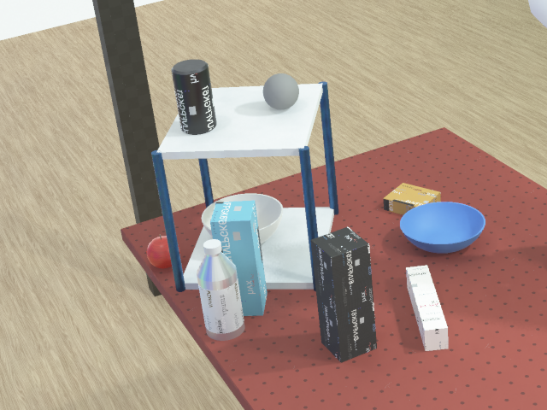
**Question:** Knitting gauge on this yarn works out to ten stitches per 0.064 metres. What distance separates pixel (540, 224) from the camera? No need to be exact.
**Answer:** About 2 metres.

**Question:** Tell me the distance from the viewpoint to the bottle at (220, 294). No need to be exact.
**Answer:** About 1.8 metres.

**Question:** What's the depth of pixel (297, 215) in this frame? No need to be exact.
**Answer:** About 2.1 metres.

